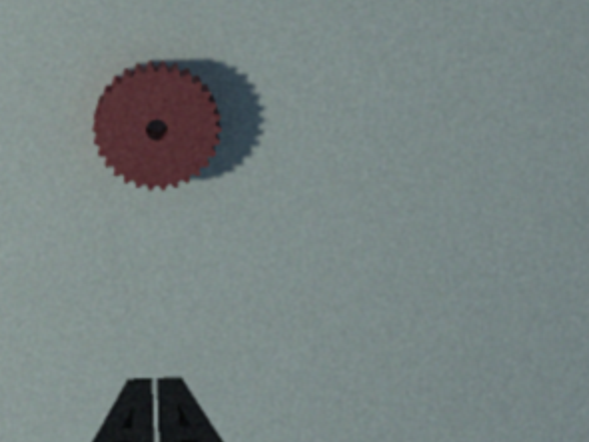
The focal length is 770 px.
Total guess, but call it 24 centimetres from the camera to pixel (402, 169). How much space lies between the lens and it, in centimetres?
31
